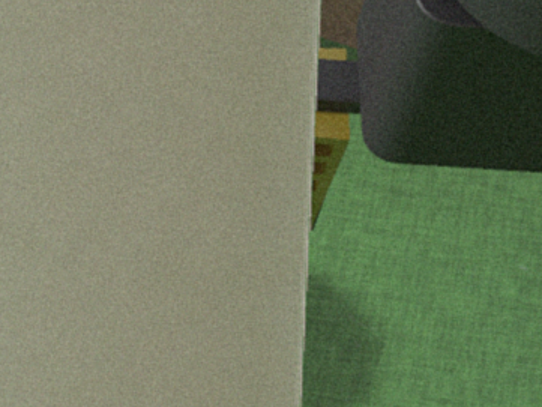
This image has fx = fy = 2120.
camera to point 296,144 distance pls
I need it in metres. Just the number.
0.177
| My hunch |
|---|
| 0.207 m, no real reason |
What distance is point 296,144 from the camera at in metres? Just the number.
0.177
